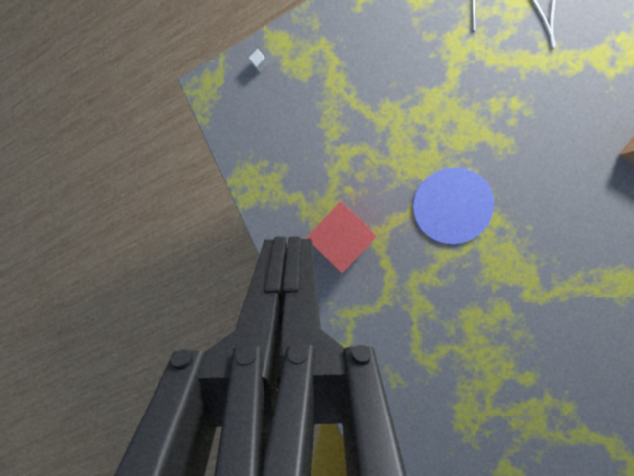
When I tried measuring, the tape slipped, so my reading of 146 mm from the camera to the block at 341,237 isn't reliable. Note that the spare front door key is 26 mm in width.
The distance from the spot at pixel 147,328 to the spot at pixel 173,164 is 696 mm.
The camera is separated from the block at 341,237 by 360 mm.
